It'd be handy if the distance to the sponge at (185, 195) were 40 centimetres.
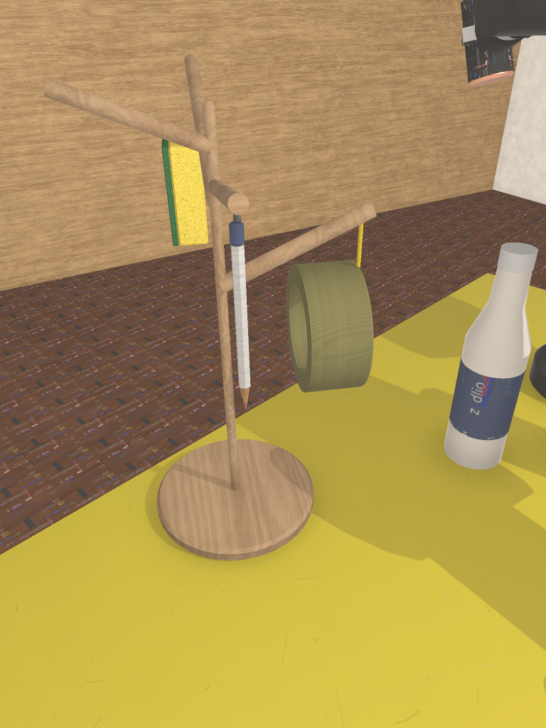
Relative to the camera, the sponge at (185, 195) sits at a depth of 56 centimetres.
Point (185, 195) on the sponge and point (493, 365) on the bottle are 34 centimetres apart.
